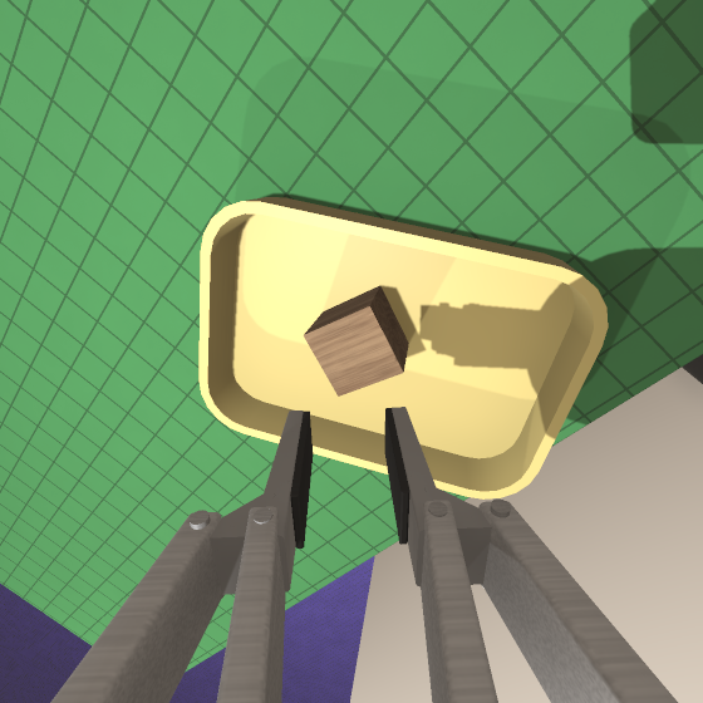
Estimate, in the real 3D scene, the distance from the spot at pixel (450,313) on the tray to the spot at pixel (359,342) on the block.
73 mm
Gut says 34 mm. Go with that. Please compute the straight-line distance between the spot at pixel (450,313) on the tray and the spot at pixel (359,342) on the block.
They're about 73 mm apart.
